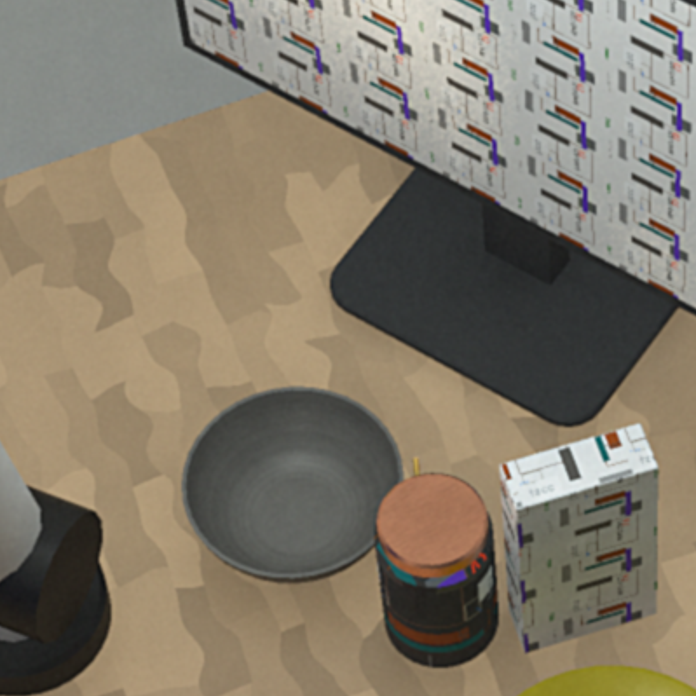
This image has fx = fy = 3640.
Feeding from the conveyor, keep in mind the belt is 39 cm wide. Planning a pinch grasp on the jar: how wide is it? Roughly 7 cm.
